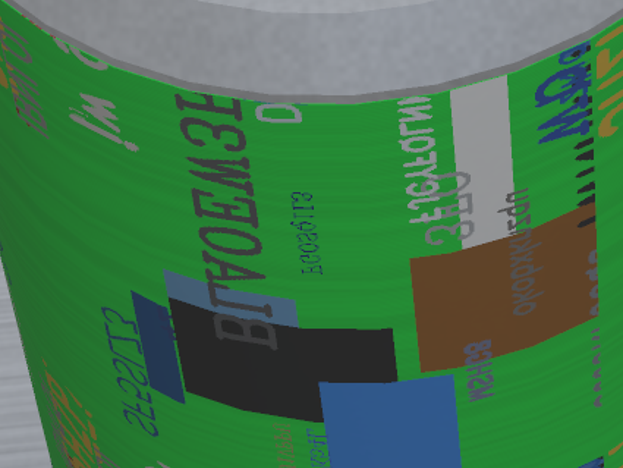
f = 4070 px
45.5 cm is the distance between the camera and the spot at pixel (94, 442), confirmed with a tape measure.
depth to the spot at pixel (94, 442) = 45.5 cm
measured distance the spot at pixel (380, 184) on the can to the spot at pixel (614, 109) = 2.4 cm
